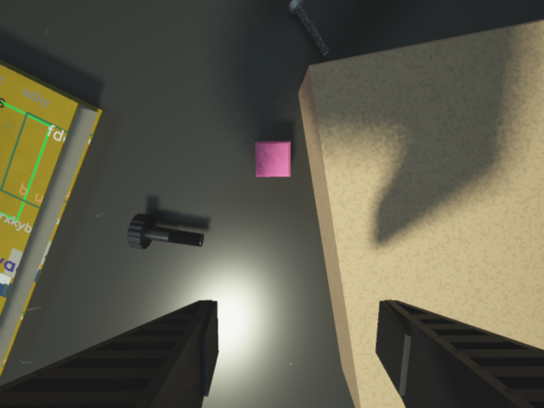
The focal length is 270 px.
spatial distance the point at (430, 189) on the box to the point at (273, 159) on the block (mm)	71
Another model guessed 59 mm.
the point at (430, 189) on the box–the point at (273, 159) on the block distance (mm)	71
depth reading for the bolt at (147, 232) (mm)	146
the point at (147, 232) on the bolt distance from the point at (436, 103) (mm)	148
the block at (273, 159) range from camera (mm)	135
